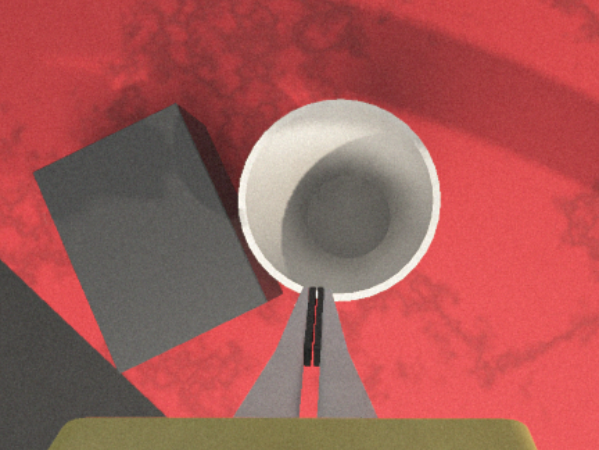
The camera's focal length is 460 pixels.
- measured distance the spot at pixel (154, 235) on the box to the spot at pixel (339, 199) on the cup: 11.2 centimeters
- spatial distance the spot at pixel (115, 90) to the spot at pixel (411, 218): 22.4 centimeters
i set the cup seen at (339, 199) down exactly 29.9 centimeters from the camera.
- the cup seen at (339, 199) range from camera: 29.9 centimeters
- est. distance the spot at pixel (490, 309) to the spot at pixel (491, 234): 4.8 centimeters
